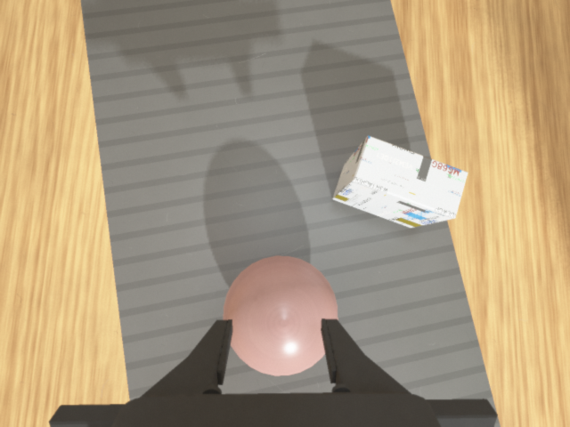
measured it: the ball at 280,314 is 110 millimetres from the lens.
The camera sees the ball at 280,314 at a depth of 110 millimetres.
